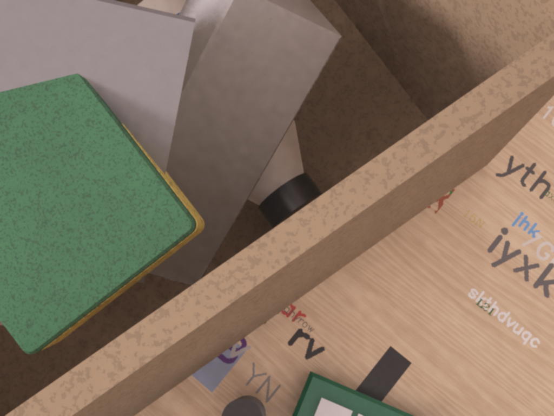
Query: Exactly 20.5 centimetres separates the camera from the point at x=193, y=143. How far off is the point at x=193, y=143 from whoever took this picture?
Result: 20.5 centimetres
